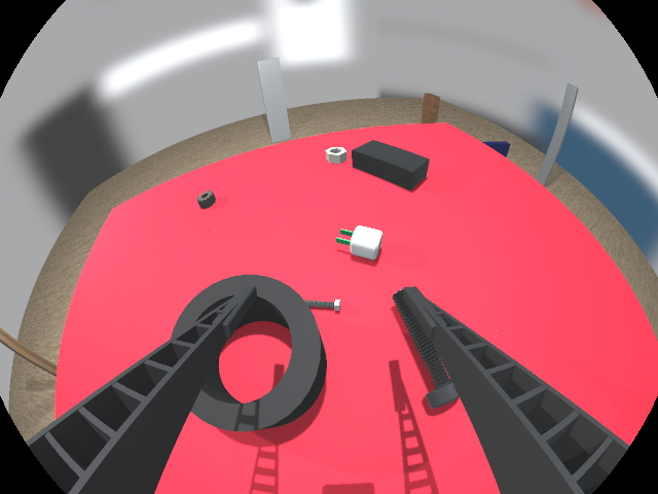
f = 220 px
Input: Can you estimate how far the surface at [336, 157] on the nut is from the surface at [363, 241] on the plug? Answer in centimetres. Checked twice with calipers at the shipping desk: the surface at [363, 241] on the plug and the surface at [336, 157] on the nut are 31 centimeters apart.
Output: The answer is 31 centimeters.
